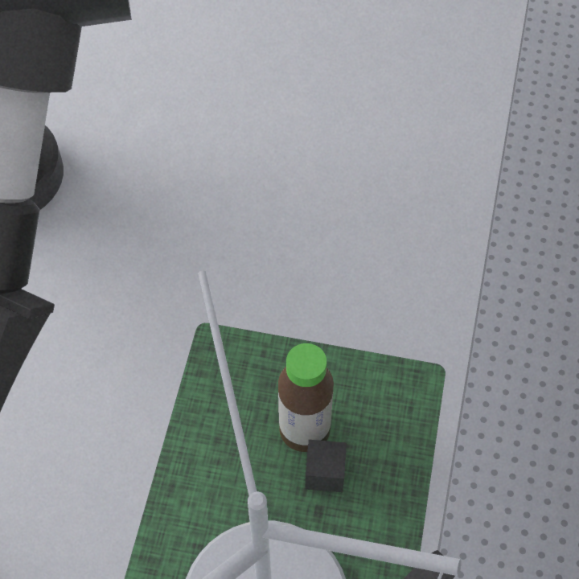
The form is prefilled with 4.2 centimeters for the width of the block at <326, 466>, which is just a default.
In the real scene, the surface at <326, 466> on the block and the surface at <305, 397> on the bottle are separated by 7.4 centimeters, point to point.
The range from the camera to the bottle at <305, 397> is 78.9 centimeters.
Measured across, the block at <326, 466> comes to 3.1 centimeters.
